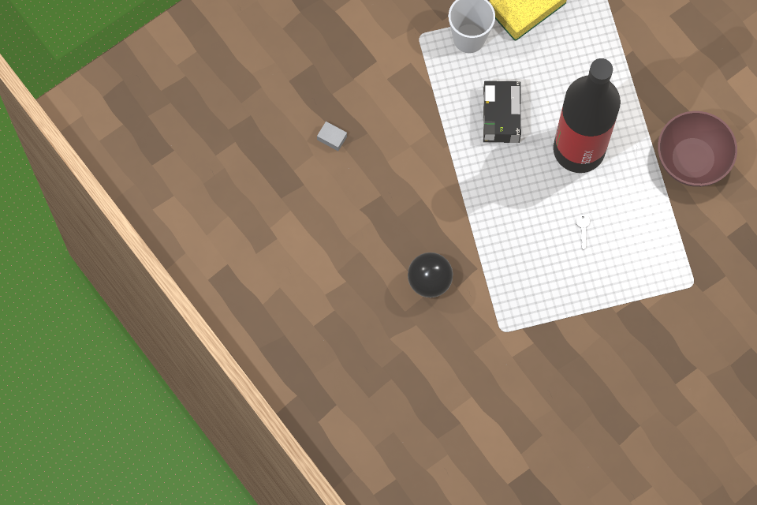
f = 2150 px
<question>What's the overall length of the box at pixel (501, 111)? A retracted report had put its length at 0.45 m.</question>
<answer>Approx. 0.09 m</answer>
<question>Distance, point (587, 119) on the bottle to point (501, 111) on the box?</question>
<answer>Approx. 0.21 m</answer>
